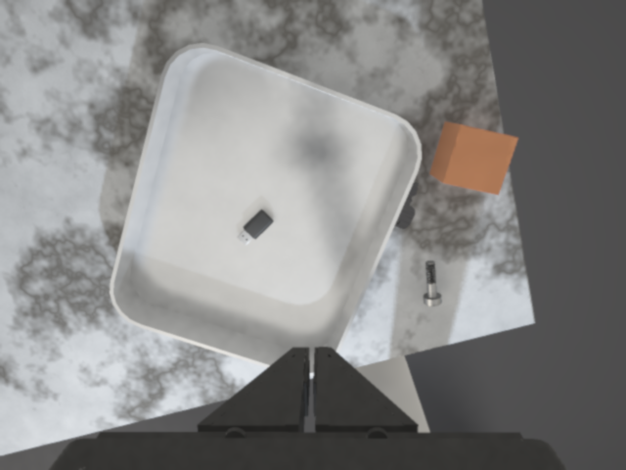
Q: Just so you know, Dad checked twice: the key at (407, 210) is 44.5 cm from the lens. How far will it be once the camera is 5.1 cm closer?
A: 39.4 cm
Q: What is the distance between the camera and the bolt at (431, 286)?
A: 45.8 cm
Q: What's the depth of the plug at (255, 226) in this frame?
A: 44.2 cm
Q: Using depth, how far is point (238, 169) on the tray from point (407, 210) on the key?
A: 17.3 cm
